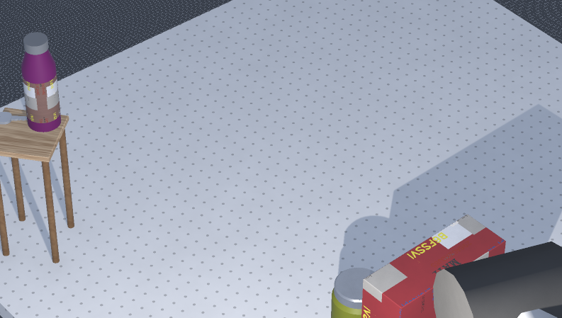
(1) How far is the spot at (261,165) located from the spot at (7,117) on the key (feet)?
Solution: 1.3 feet
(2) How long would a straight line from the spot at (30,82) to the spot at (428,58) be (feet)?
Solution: 2.4 feet
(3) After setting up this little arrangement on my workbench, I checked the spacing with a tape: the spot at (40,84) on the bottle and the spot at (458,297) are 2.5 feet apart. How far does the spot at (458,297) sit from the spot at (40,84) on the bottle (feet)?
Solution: 2.5 feet
